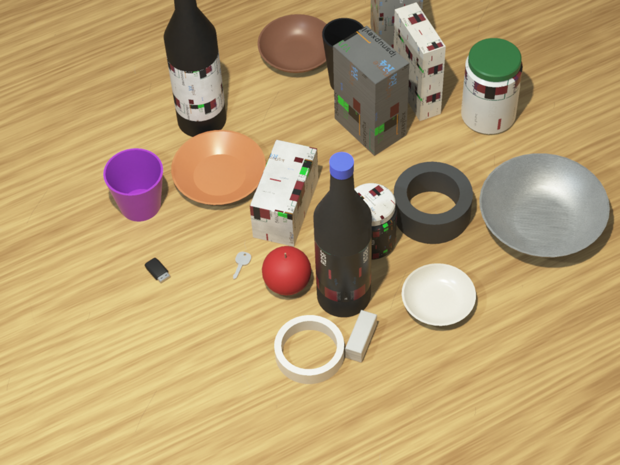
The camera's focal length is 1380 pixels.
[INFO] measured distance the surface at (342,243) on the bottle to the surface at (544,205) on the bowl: 0.4m
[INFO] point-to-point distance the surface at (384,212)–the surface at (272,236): 0.2m
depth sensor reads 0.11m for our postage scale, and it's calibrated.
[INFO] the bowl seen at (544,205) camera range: 2m
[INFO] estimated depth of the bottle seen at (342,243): 1.8m
